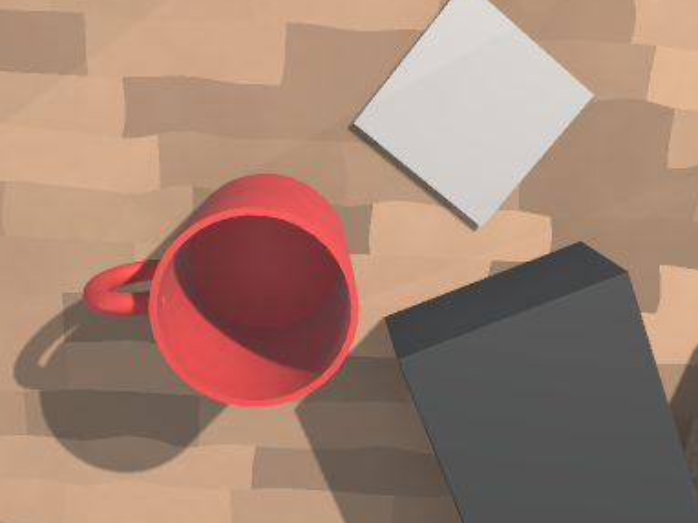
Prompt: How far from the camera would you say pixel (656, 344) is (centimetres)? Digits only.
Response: 42.9

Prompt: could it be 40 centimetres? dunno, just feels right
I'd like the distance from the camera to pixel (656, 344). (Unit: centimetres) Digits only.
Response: 42.9

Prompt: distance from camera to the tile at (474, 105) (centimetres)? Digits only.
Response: 39

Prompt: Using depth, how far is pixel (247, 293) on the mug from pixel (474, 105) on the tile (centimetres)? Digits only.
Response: 14.7

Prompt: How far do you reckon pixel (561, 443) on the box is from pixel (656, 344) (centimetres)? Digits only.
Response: 9.8

